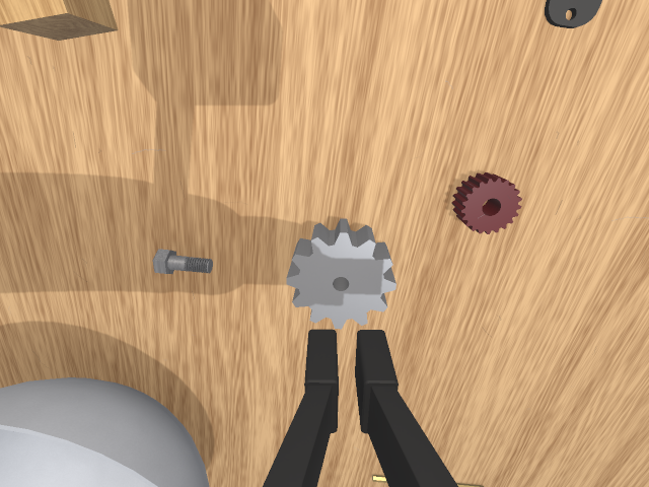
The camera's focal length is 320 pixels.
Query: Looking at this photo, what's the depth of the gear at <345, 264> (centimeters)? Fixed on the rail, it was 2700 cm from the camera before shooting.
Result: I think there's been a mix-up: it looks like 15.1 cm, not 2700 cm.
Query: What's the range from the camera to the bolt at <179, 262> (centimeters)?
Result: Approximately 16.7 cm.
